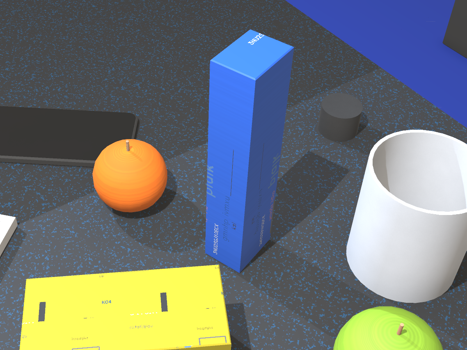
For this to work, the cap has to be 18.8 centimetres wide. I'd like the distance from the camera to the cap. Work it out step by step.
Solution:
Physical size ≈ 3.9 cm
Edge pixels: (319, 113), (359, 120)
Size in pixels = √((359 − 319)² + (120 − 113)²) = 41 px
Focal length ≈ 690 px
Depth = focal length × physical size ÷ size in pixels = 690 × 3.9 ÷ 41 = 65.6 cm
